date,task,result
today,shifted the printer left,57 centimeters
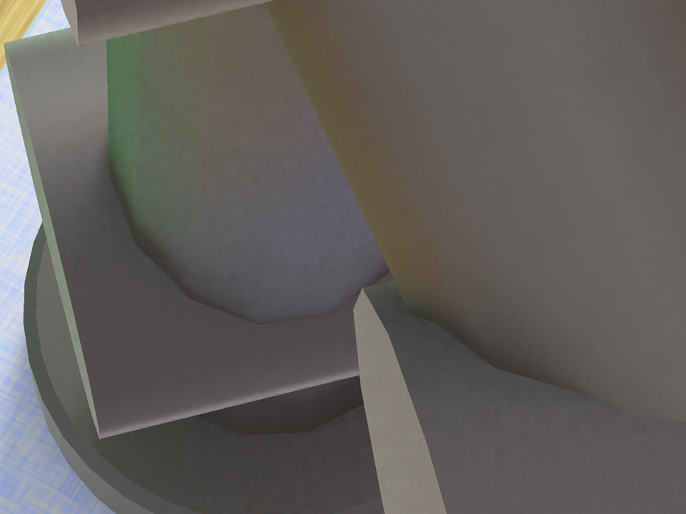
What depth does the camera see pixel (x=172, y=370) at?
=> 104.5 centimeters
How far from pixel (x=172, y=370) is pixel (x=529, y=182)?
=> 46.7 centimeters
